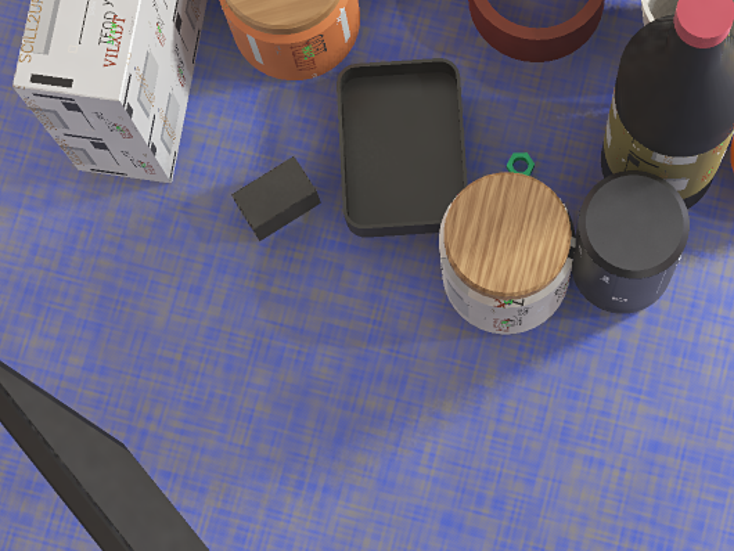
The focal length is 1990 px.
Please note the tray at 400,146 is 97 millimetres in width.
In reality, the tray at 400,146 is 97 millimetres wide.
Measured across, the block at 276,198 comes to 55 millimetres.
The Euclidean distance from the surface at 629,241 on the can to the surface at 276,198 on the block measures 284 millimetres.
